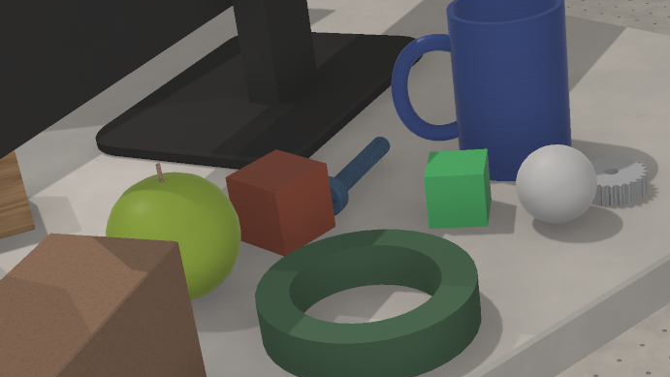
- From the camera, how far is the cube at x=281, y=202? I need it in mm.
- 726 mm
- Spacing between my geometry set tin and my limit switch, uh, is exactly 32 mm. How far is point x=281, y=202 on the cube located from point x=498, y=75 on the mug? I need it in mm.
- 145 mm
